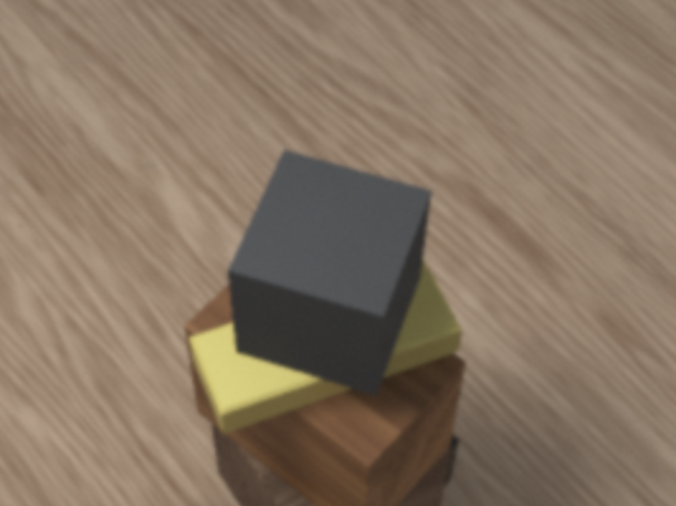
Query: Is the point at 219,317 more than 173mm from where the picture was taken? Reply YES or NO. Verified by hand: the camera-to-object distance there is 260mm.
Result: YES
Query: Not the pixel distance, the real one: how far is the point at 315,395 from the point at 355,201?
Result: 39mm
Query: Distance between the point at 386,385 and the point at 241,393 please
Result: 29mm
